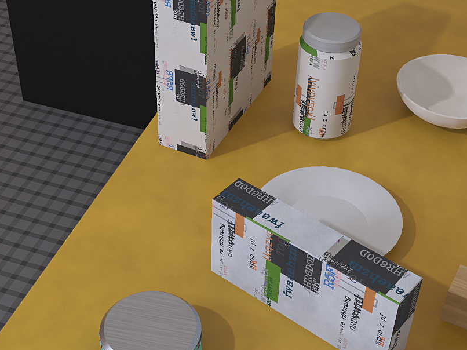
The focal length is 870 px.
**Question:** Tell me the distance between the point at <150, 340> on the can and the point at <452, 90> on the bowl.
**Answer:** 53 centimeters

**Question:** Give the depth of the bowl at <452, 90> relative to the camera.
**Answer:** 104.2 centimeters

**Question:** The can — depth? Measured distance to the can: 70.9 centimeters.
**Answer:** 70.9 centimeters

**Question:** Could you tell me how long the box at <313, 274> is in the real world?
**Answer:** 19.5 centimeters

